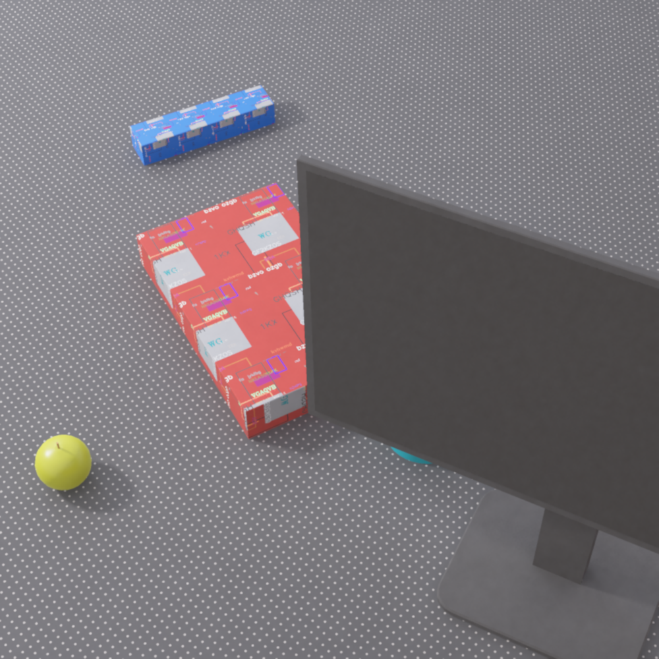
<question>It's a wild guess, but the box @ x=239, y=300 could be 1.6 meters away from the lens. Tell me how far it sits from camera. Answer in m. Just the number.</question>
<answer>1.551</answer>
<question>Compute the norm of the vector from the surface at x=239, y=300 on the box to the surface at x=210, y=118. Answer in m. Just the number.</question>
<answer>0.371</answer>
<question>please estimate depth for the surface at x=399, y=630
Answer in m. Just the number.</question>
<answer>1.321</answer>
